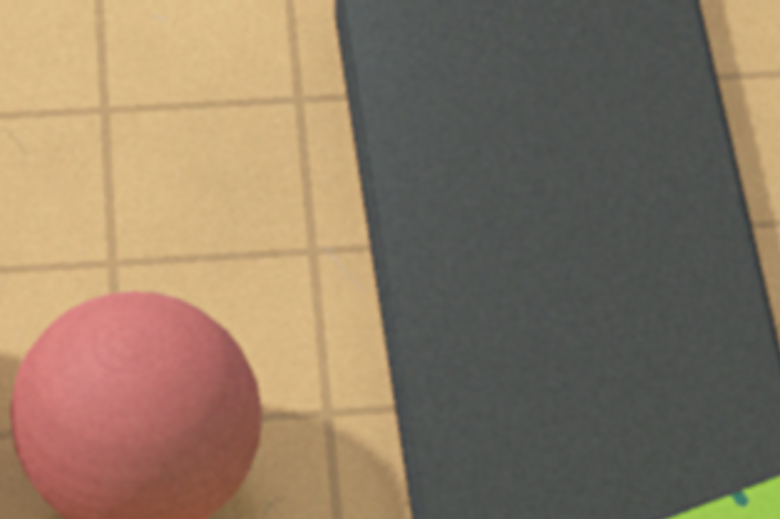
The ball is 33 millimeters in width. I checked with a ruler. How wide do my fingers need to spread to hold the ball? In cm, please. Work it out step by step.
Physical size ≈ 3.3 cm, as given
So the width is 3.3 cm.
